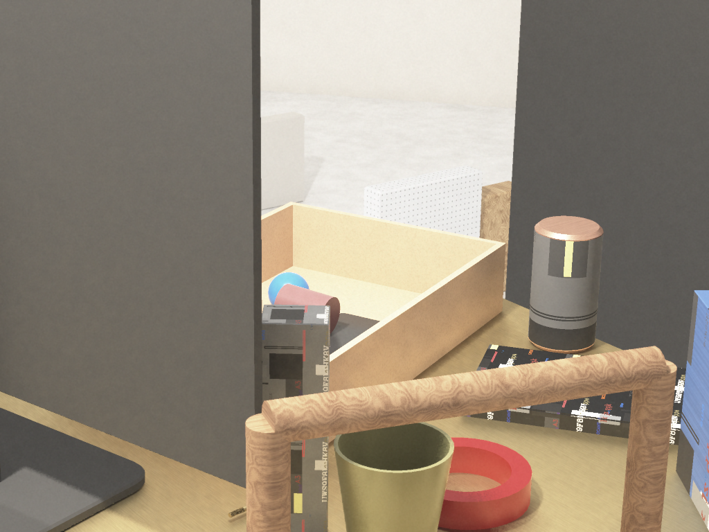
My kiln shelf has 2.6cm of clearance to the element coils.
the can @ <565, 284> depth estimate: 141.7cm
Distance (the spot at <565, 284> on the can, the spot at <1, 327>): 55.7cm
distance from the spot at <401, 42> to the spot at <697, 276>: 322.4cm
